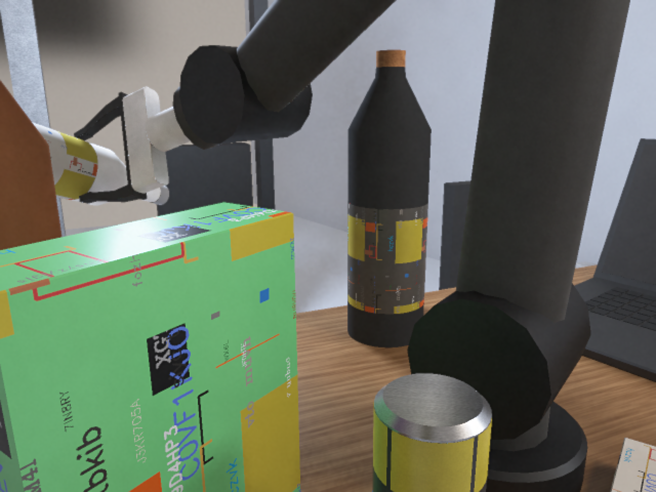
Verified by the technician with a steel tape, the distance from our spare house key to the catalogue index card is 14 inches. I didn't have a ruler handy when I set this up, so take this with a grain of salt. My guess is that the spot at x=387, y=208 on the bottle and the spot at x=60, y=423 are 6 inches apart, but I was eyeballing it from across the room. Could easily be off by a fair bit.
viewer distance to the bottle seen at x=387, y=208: 22 inches
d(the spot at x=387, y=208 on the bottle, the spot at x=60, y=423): 16 inches
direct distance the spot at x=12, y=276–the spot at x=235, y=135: 14 inches
